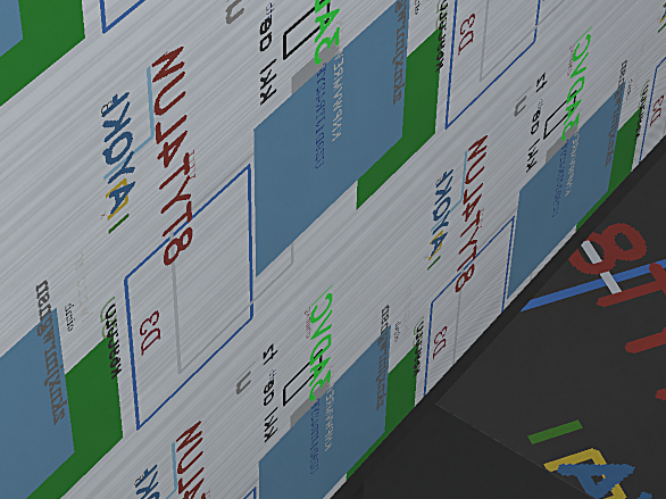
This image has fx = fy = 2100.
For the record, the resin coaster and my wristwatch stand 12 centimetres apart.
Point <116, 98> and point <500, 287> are 23.2 centimetres apart.
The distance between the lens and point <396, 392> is 54.9 centimetres.
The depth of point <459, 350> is 57.4 centimetres.
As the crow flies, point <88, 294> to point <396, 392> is 17.4 centimetres.
